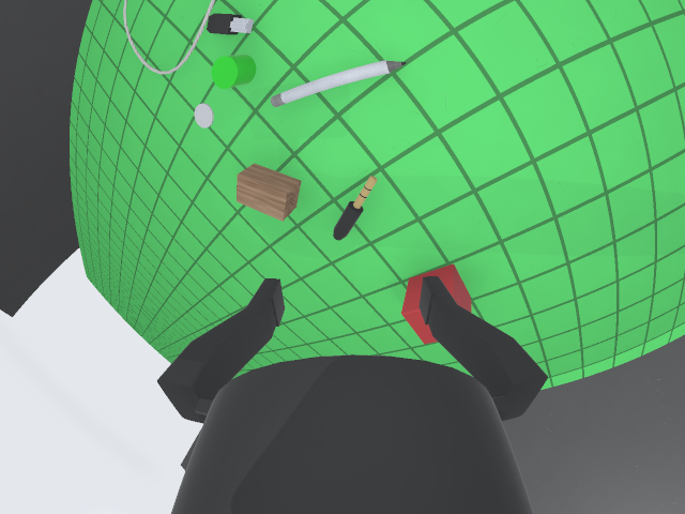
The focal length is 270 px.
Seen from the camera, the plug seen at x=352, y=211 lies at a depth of 21 centimetres.
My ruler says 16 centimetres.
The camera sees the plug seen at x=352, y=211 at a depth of 16 centimetres.
